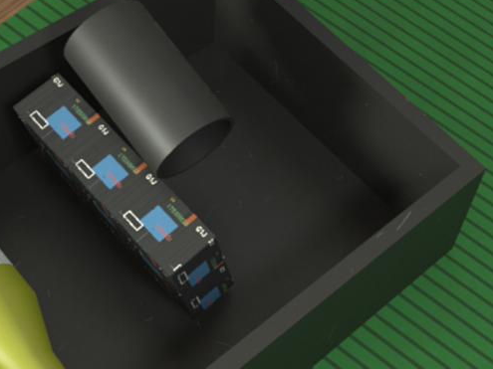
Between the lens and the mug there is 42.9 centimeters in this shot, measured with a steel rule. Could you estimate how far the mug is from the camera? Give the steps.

Distance from the camera = 42.9 cm (your figure)
There's nothing to calculate: the depth is 42.9 cm.
